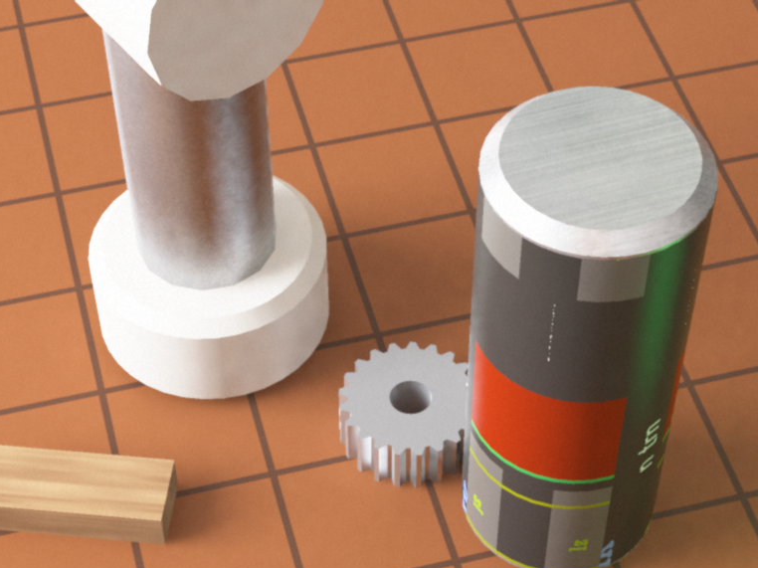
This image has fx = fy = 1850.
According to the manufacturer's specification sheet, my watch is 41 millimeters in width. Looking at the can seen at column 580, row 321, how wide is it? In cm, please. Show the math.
Depth ≈ 43.6 cm
Endpoints: (472, 310), (684, 352)
Size in pixels = √((684 − 472)² + (352 − 310)²) = 216 px
Actual size = depth × size in pixels / focal length = 43.6 × 216 / 1850 = 5.1 cm
